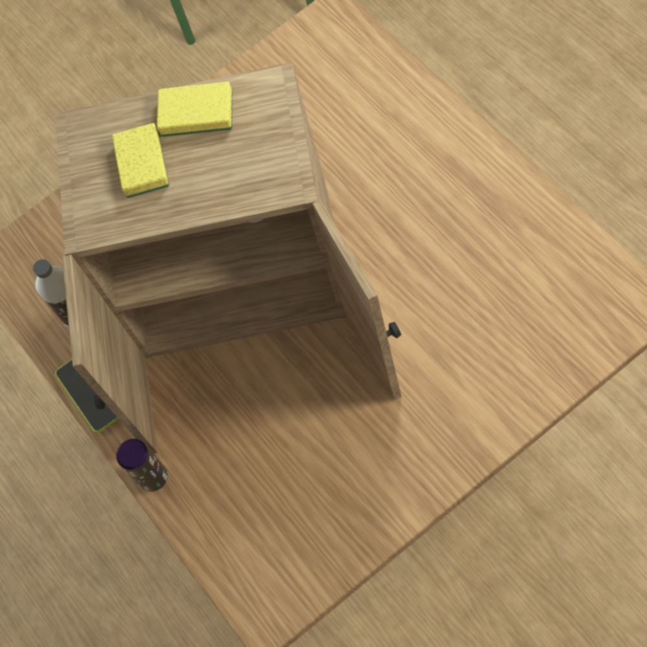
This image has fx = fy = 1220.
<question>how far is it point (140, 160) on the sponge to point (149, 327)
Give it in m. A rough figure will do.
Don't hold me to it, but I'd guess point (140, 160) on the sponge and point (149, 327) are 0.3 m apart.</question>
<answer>0.4 m.</answer>
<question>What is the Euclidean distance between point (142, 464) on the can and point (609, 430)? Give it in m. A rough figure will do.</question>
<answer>1.4 m.</answer>
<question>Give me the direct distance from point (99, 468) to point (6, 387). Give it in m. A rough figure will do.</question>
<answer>0.4 m.</answer>
